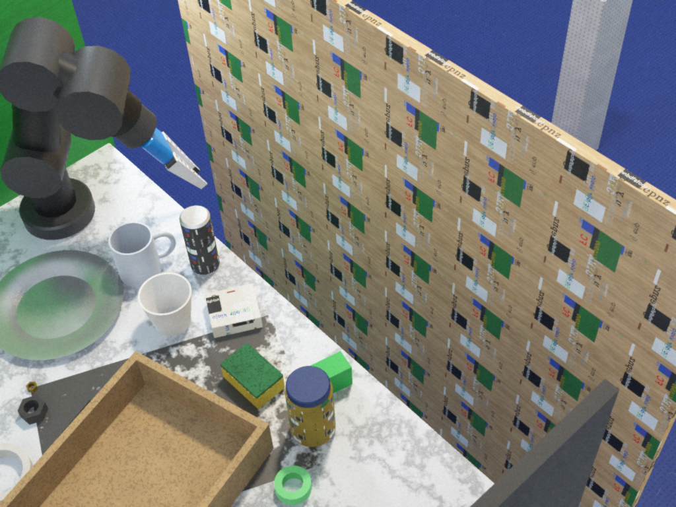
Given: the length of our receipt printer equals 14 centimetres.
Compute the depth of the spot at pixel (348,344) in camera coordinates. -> 222 centimetres
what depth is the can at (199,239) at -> 165 centimetres
